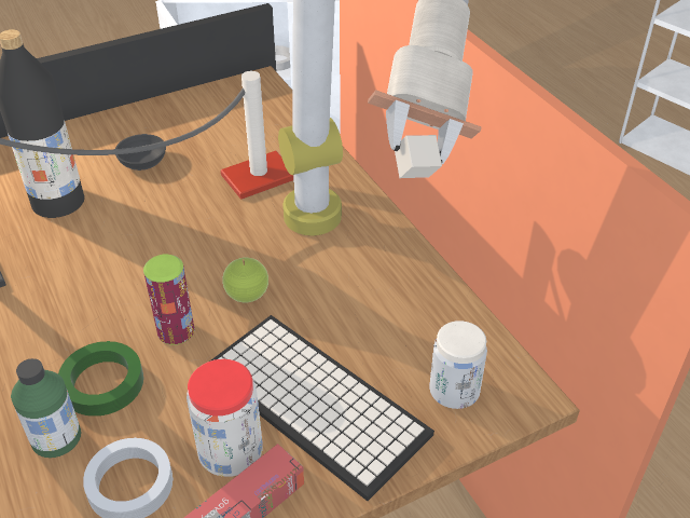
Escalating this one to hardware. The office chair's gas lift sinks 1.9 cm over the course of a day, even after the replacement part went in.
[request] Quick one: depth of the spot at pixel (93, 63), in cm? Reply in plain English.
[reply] Around 159 cm.
